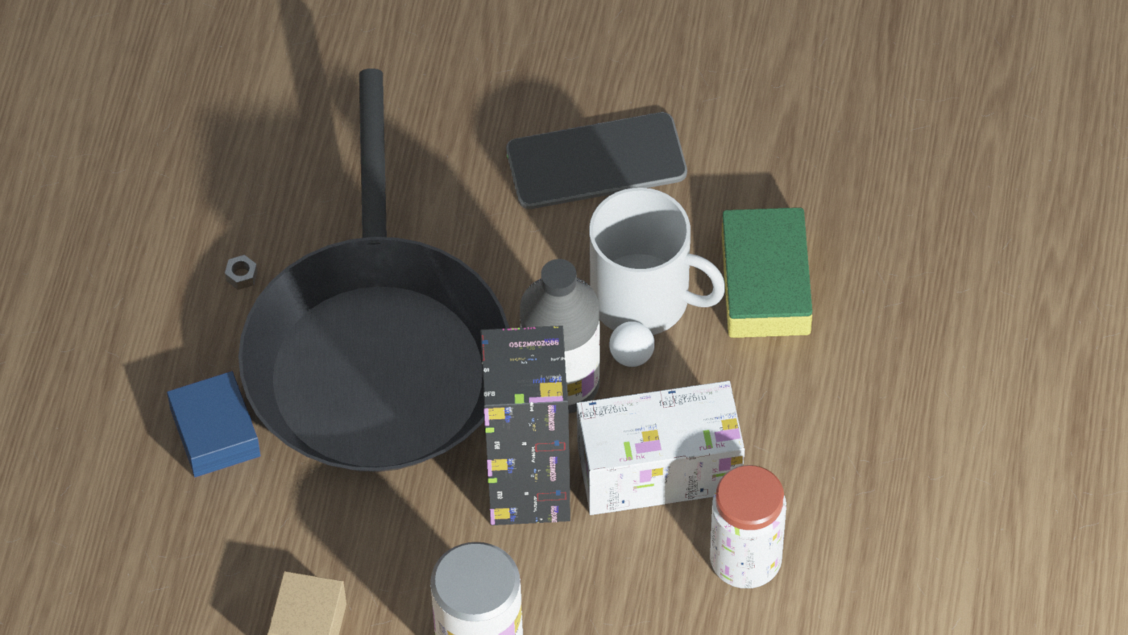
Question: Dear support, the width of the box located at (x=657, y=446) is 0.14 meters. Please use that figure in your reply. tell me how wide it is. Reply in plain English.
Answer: 0.14 meters, as you mentioned.

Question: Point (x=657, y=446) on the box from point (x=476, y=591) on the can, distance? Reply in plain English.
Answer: 0.22 meters

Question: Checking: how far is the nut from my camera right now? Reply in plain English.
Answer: 3.38 meters.

